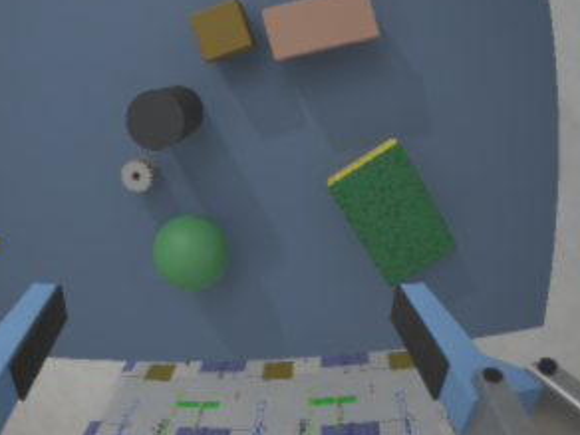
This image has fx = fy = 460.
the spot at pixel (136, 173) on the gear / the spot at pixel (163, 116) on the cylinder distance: 92 mm
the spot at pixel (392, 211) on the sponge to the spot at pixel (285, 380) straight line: 603 mm
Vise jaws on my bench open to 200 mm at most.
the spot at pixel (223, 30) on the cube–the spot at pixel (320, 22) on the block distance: 75 mm
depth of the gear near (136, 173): 393 mm
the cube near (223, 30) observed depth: 325 mm
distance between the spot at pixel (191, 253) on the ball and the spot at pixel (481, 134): 273 mm
